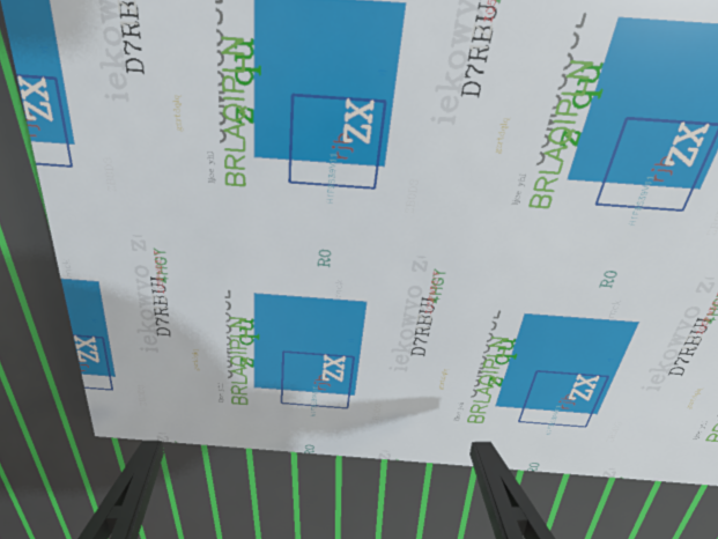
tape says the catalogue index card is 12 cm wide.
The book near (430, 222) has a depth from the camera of 11.8 cm.
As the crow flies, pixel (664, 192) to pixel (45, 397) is 17.1 cm.
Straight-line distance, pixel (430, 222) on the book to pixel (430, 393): 4.9 cm.
